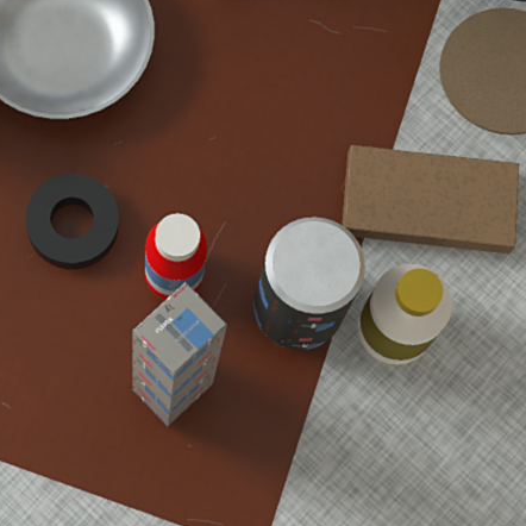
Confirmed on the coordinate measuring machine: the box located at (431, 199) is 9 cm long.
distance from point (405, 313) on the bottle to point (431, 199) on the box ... 10 cm
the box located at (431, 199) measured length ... 9 cm
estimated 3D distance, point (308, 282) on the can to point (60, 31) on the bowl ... 22 cm
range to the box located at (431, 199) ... 87 cm
